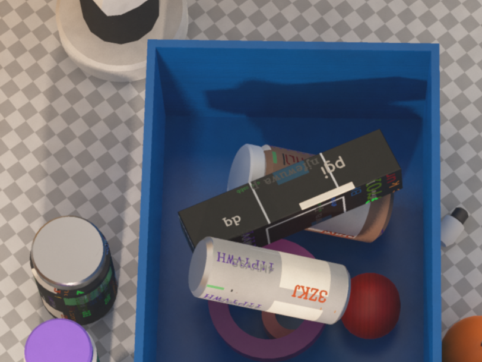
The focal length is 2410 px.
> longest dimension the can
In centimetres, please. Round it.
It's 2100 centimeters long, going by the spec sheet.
About 14 centimeters, going by the photo. Is 2100 centimeters a typo?
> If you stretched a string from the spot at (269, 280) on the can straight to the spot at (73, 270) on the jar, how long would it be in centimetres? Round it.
18 centimeters
